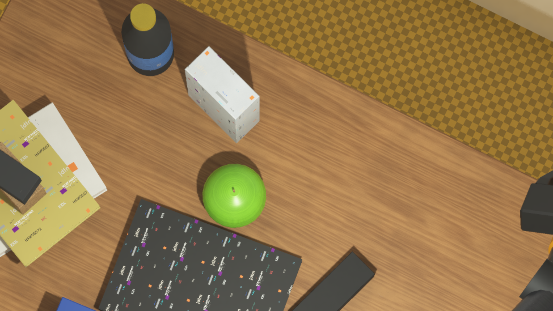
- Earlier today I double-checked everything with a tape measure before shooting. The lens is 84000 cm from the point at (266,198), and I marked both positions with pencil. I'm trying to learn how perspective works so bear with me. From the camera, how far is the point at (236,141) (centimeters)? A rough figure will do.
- ~357 cm.
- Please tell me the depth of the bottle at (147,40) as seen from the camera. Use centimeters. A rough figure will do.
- ~343 cm.
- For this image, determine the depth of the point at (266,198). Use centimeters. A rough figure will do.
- I think there's been a mix-up: it looks like 357 cm, not 84000 cm.
